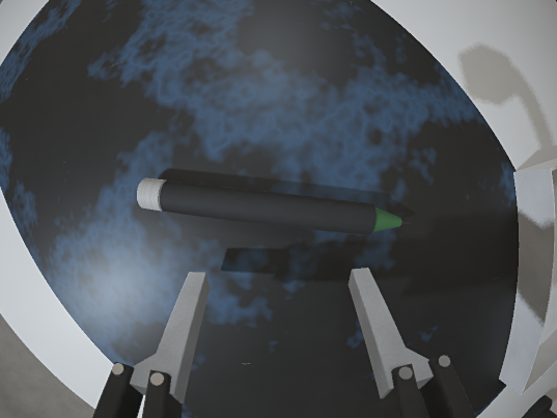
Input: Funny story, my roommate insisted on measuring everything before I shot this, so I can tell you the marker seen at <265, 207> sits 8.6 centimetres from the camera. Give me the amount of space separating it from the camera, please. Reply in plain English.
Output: Depth: 8.6 centimetres.
